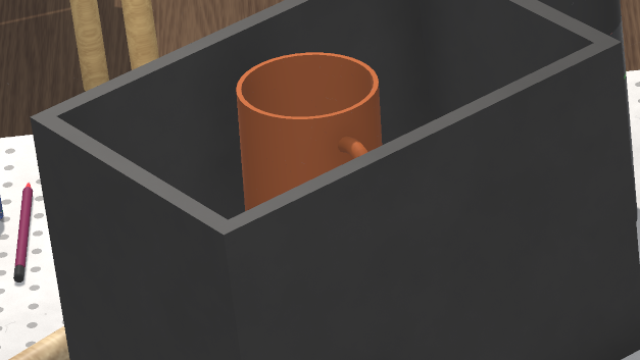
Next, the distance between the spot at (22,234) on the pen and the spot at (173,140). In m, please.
0.27
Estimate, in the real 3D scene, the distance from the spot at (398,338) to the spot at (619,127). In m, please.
0.19
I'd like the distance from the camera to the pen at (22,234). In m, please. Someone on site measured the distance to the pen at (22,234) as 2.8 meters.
2.8
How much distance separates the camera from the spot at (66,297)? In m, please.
2.57
